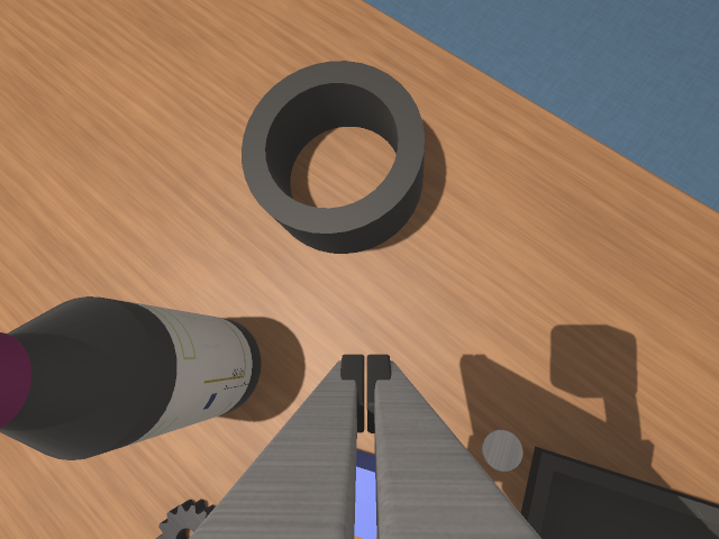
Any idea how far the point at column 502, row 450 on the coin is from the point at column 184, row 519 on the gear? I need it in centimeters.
~19 cm
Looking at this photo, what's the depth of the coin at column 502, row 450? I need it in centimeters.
~23 cm
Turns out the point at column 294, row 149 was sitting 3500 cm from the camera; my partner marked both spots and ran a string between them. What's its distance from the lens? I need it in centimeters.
Roughly 28 cm. The 3500 cm figure must have the wrong number or unit.
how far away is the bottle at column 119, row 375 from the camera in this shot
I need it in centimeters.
~15 cm
